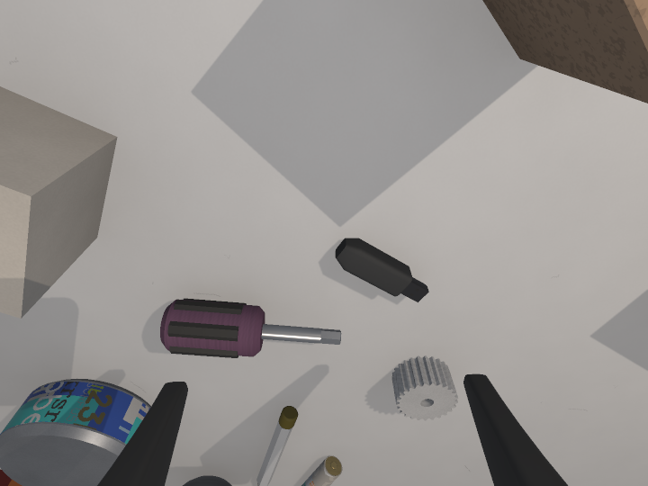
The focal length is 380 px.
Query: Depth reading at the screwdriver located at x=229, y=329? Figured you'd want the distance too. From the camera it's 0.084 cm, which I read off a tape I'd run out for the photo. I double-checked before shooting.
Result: I think there's been a mix-up: it looks like 17.4 cm, not 0.084 cm.
